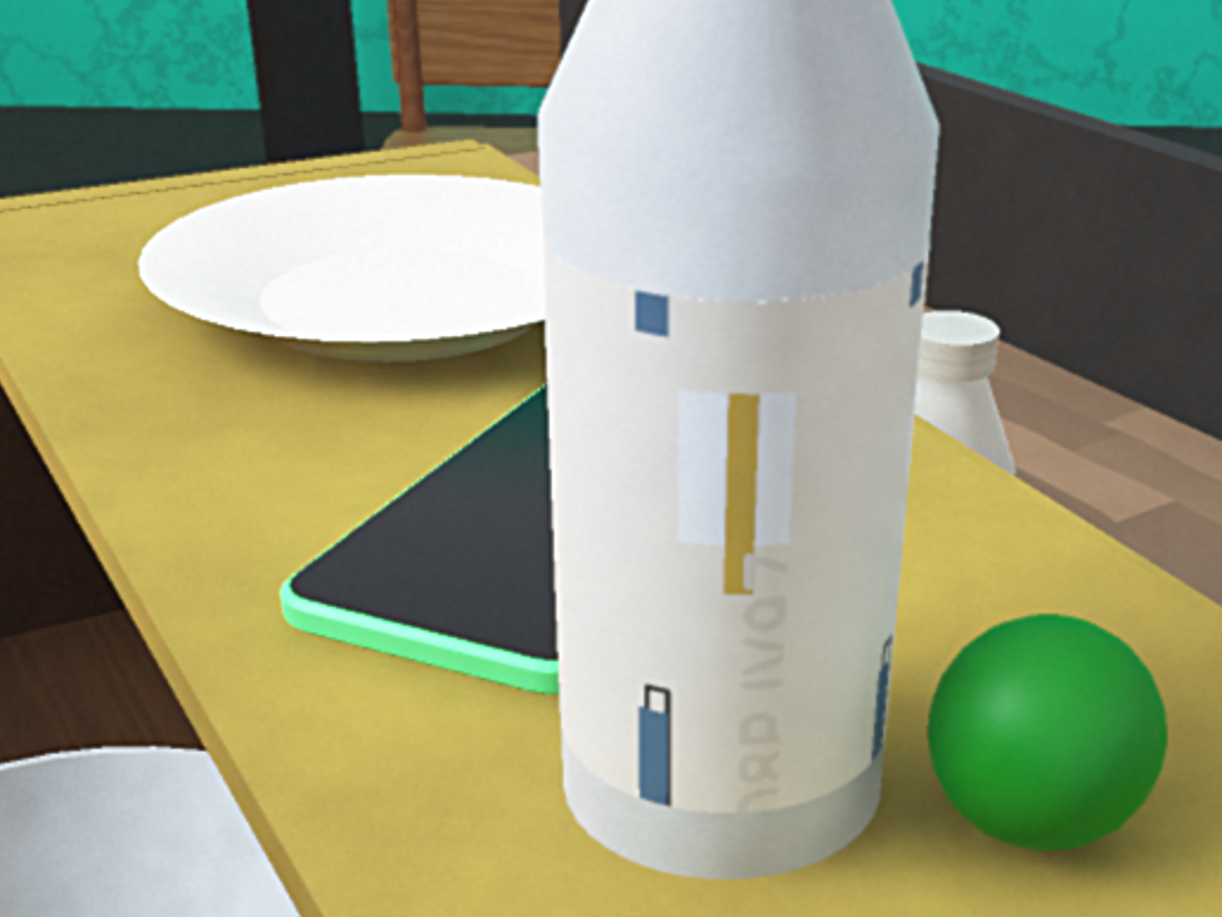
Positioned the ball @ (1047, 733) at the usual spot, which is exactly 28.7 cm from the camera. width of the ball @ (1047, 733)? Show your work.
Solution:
Distance from the camera = 28.7 cm (from the question)
Opposite edges: (927, 732), (1166, 732)
Apparent span = 1166 - 927 = 239 px
Focal length ≈ 1690 px
Physical span = distance from the camera · apparent span / focal length = 28.7 · 239 / 1690 = 4.1 cm
